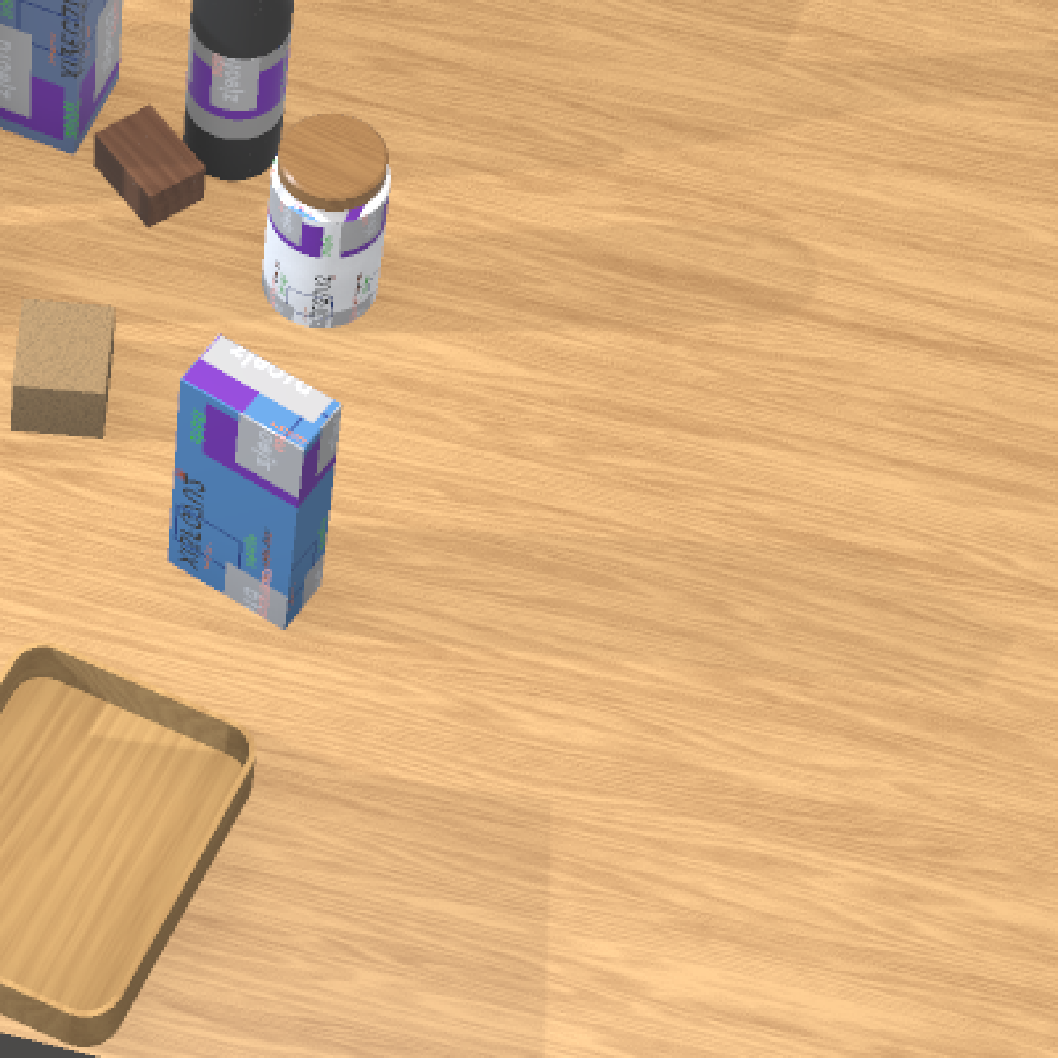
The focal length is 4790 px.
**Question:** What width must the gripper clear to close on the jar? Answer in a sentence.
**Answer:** I'd put it at 0.07 meters.

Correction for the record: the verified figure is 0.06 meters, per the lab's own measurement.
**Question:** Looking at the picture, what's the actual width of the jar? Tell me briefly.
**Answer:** 0.06 meters wide.

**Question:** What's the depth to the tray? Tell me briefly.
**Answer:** Depth: 2.36 meters.

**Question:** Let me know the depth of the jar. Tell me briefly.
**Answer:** Depth: 2.46 meters.

